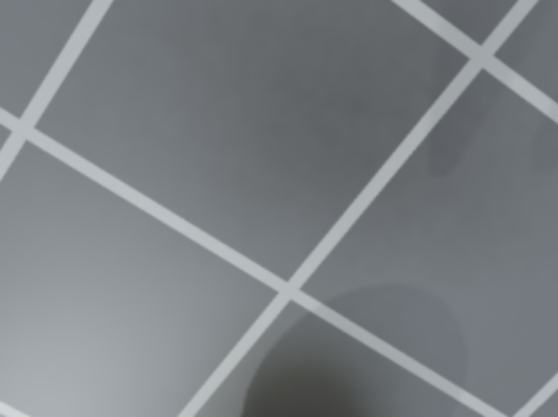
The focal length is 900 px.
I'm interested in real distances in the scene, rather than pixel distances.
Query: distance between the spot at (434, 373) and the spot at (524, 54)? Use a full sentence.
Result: A straight line from the spot at (434, 373) to the spot at (524, 54) would be 6.7 cm long.
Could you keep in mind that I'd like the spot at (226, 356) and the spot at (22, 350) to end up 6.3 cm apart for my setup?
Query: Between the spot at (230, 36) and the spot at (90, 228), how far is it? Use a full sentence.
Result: In the real scene, the spot at (90, 228) and the spot at (230, 36) are separated by 4.5 cm, point to point.
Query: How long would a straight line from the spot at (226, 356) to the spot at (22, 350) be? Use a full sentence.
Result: In the real scene, the spot at (226, 356) and the spot at (22, 350) are separated by 4 cm, point to point.
